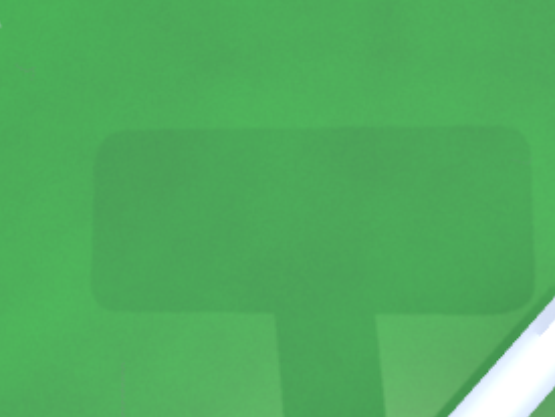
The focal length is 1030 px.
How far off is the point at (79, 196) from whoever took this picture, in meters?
0.197
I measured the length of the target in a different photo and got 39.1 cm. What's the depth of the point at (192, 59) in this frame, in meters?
0.201
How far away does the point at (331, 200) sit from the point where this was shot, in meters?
0.192
